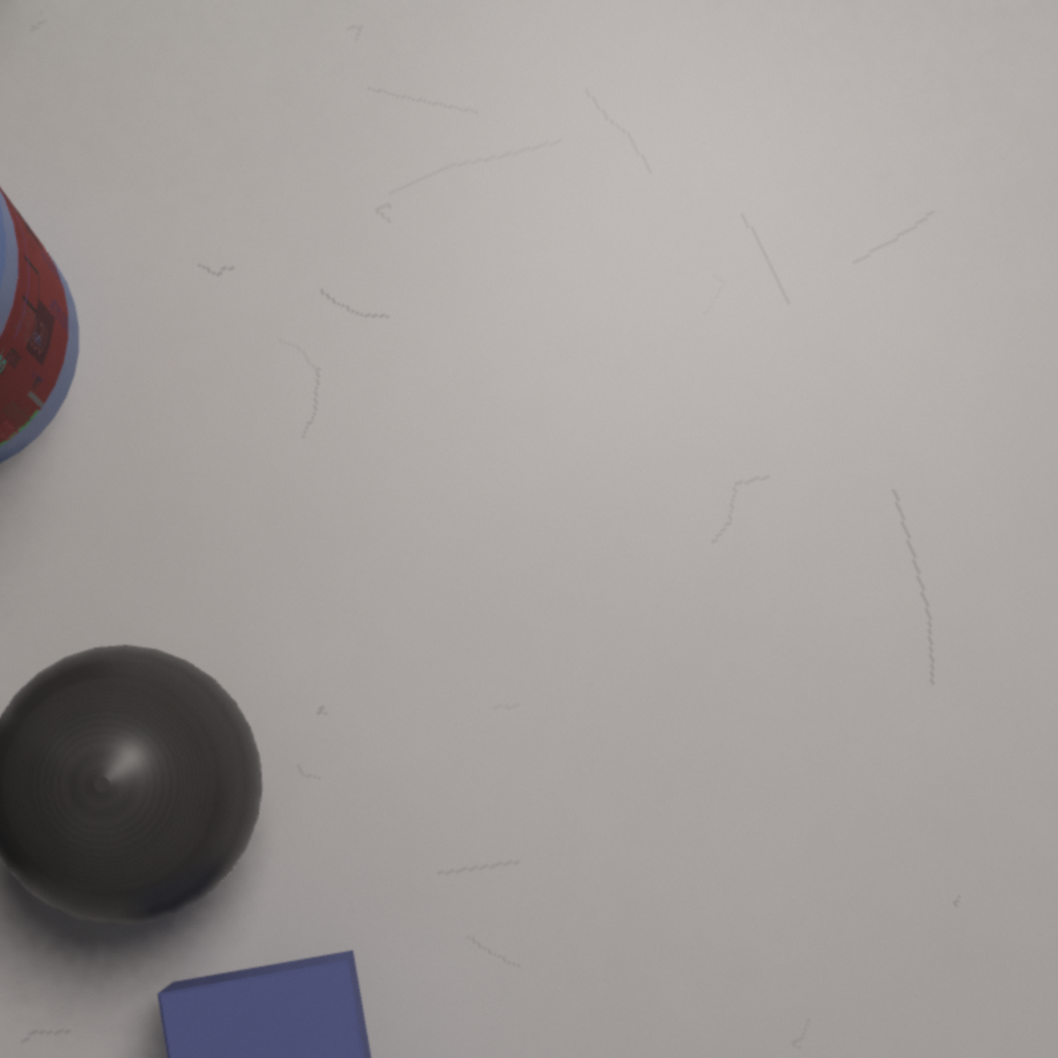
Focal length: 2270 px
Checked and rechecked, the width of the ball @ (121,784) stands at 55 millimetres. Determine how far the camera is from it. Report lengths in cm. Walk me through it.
Physical span ≈ 5.5 cm (from the question)
Opposite edges: (21, 884), (220, 686)
Span in the image = √((220 − 21)² + (884 − 686)²) = 281 px
Distance = focal length × physical span ÷ span in the image = 2270 × 5.5 ÷ 281 = 44.4 cm
